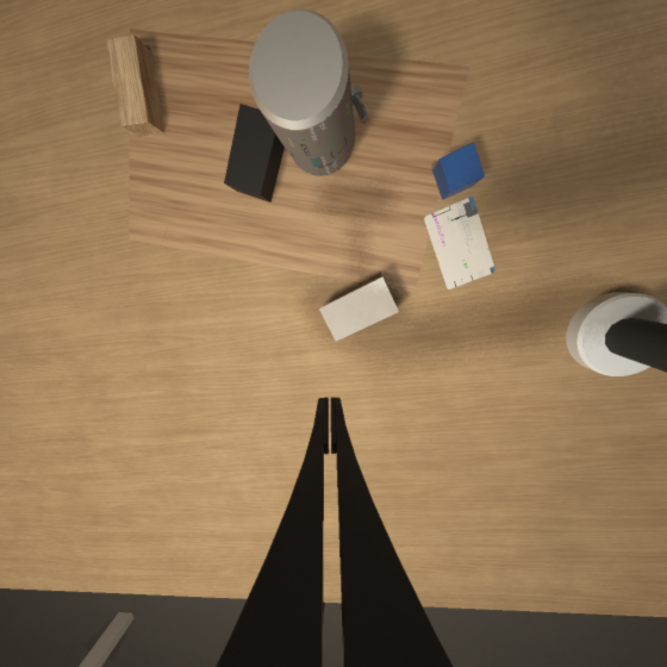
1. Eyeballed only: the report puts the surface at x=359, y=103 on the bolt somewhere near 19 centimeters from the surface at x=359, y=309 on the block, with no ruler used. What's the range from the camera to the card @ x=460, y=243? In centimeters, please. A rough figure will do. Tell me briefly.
It's 31 centimeters away.
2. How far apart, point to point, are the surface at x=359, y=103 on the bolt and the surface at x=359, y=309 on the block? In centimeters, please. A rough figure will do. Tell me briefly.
Looks like 21 centimeters.
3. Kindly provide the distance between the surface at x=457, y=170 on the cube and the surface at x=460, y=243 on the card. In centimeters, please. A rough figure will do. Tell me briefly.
Around 7 centimeters, point to point.
